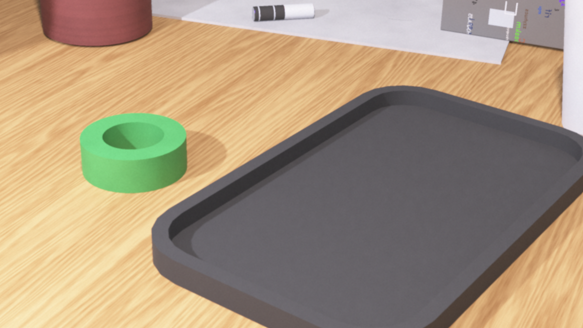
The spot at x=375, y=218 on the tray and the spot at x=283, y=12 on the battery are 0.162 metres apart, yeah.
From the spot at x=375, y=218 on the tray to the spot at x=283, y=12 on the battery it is 0.162 metres.
